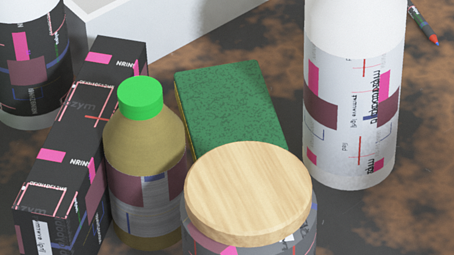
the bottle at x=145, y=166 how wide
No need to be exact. 0.06m.
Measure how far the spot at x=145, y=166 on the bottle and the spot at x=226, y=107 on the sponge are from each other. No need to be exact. 0.15m.
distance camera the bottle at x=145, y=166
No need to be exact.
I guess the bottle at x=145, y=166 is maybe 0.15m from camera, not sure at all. 0.94m.
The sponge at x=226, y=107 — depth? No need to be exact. 1.07m.
